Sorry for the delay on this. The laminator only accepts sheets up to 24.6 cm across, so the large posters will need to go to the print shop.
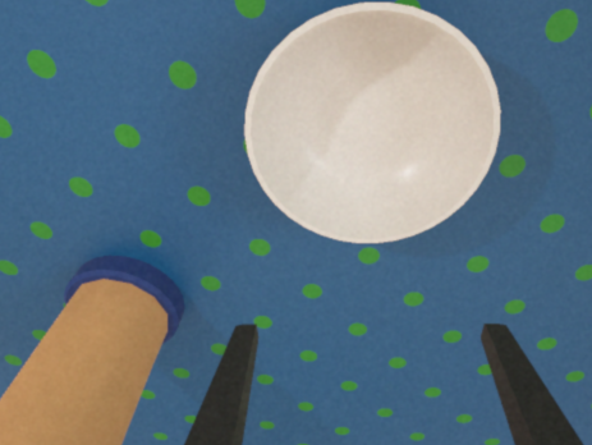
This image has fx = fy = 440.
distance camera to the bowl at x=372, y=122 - 26.5 cm
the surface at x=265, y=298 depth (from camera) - 36.5 cm
